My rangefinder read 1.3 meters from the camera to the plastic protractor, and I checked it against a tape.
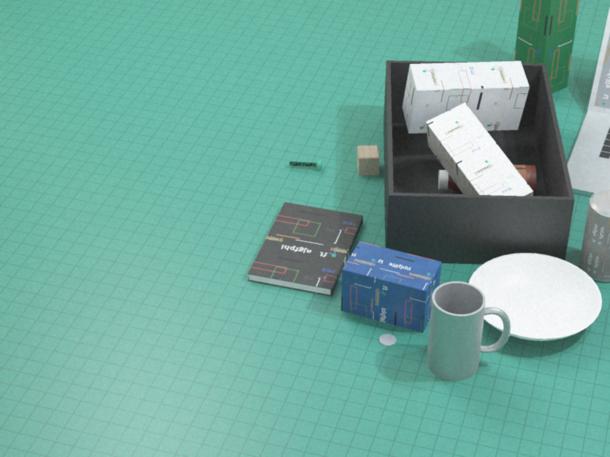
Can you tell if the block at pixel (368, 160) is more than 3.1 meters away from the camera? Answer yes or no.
No
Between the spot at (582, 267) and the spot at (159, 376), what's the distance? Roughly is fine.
Around 0.6 meters
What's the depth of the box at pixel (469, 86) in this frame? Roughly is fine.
Around 2 meters
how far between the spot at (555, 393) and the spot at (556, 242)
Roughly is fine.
Around 0.3 meters
